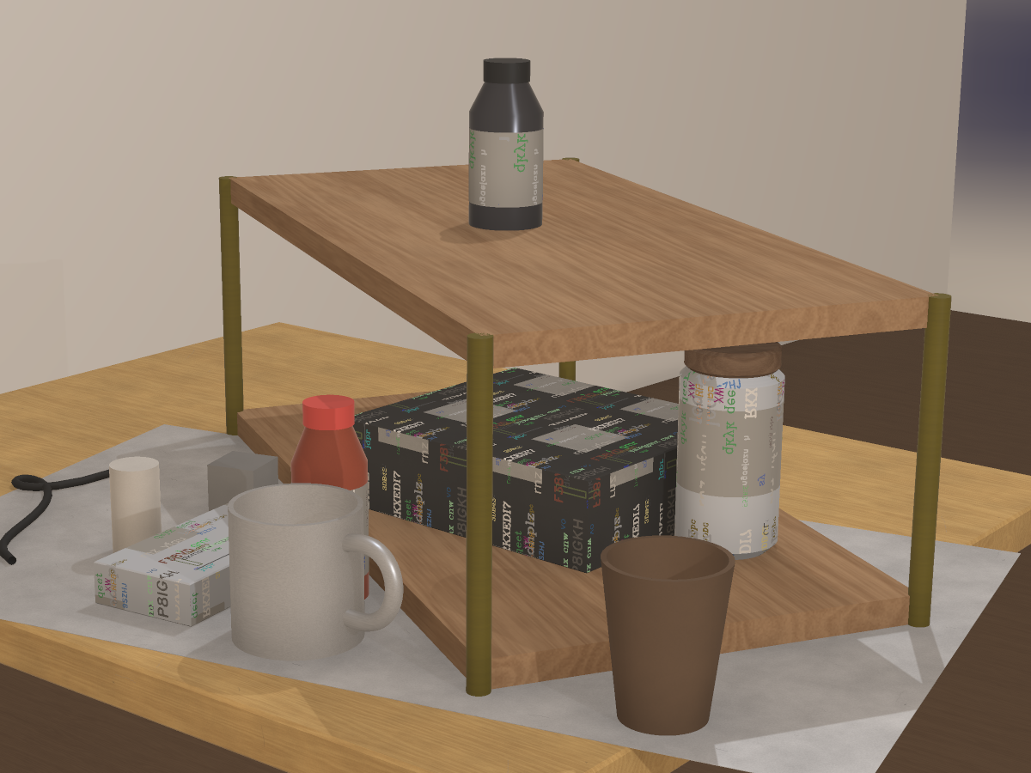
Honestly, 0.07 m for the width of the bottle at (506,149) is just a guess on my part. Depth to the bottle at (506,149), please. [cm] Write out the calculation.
Real span ≈ 4.7 cm
Opposite edges: (469, 144), (543, 144)
Apparent span = 543 − 469 = 74 px
Focal length ≈ 2040 px
Depth = focal length × real span / apparent span = 2040 × 4.7 / 74 = 129.6 cm
